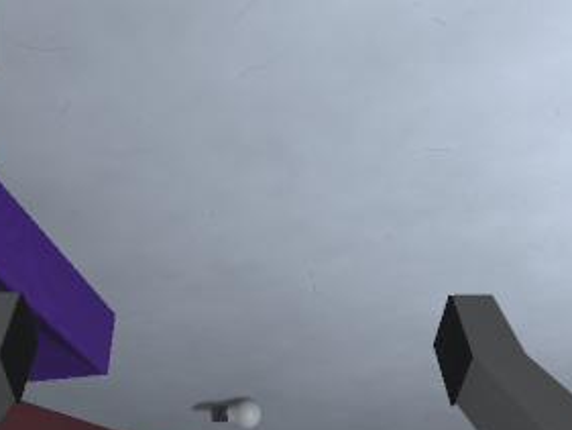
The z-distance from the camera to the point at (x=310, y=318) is 43.6 cm.
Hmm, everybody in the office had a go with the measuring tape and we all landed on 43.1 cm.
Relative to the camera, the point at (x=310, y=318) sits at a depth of 43.1 cm.
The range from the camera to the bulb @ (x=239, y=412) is 53.1 cm.
